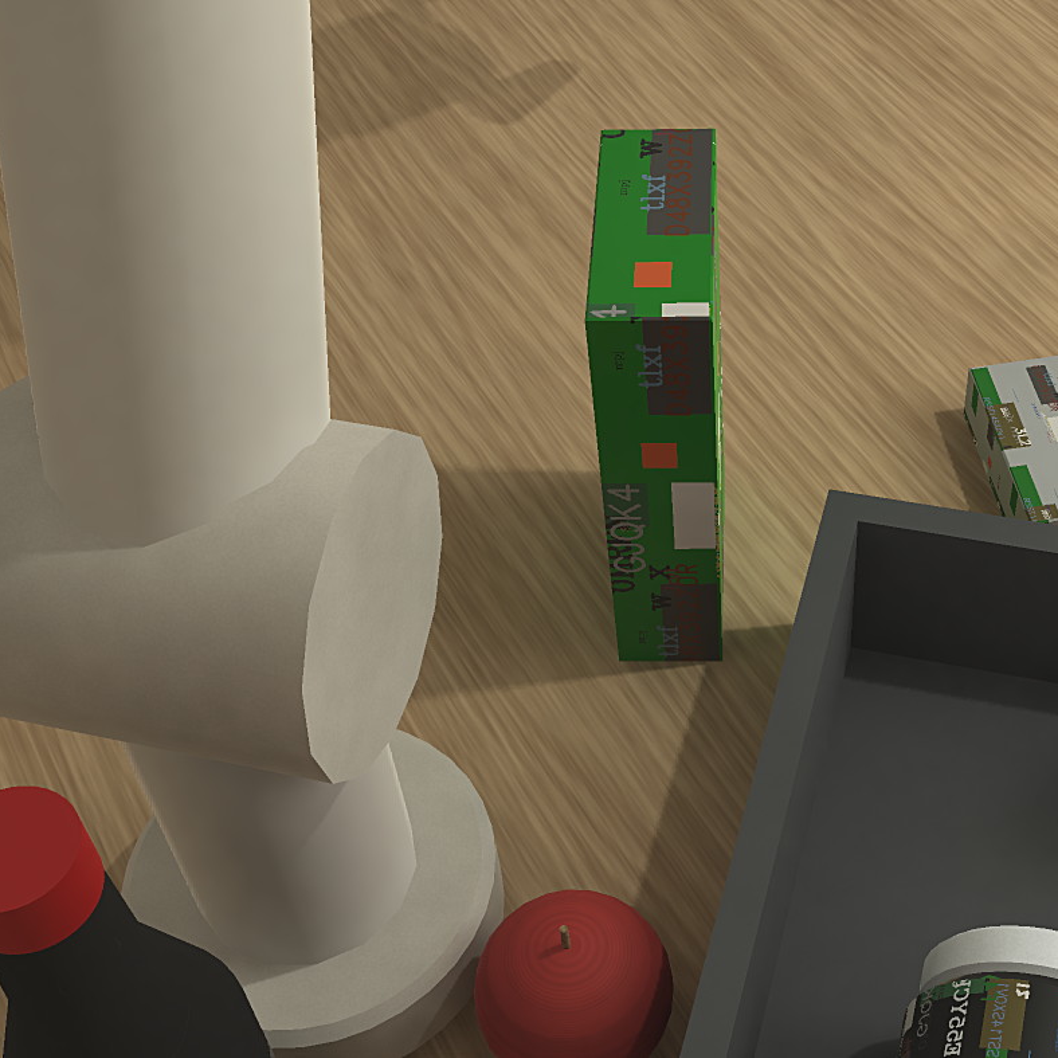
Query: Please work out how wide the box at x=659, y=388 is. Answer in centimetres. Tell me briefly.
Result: Roughly 4 cm.
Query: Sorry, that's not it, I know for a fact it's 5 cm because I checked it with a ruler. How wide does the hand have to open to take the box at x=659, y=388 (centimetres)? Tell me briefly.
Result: The stated value is 5 cm.
